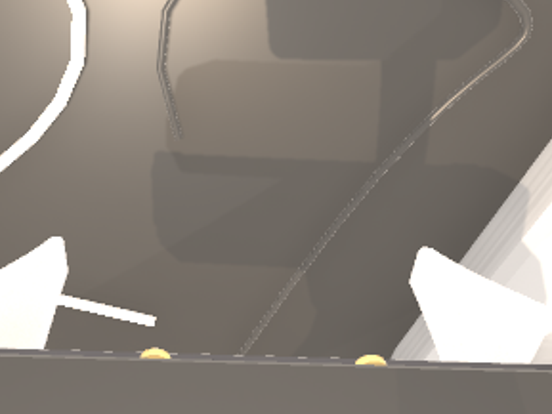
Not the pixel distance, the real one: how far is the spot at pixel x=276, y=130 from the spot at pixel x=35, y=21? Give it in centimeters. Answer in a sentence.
The straight-line distance between the spot at pixel x=276, y=130 and the spot at pixel x=35, y=21 is 10 centimetres.

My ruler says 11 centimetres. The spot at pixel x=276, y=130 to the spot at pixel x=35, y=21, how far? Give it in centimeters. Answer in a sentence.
As the crow flies, the spot at pixel x=276, y=130 to the spot at pixel x=35, y=21 is 11 centimetres.

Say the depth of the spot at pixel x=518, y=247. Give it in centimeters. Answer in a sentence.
The spot at pixel x=518, y=247 has a depth from the camera of 21 centimetres.

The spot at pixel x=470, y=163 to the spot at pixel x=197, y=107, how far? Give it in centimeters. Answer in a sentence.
The straight-line distance between the spot at pixel x=470, y=163 and the spot at pixel x=197, y=107 is 12 centimetres.

